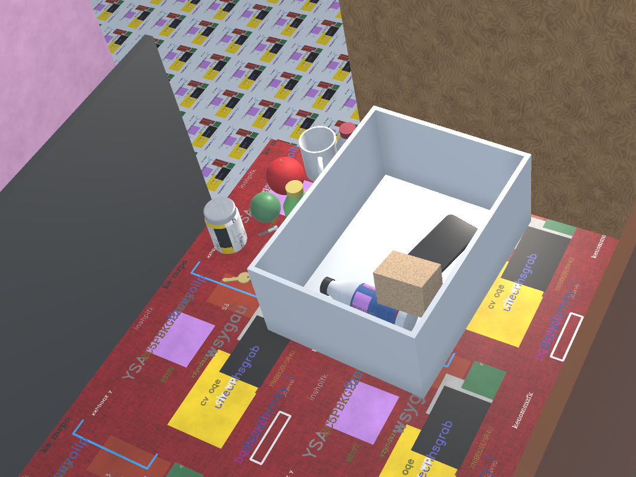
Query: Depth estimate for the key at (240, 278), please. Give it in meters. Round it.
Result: 1.8
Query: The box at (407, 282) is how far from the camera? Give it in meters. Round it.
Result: 1.6
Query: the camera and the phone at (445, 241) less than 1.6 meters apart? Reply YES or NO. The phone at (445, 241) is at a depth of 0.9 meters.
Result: YES
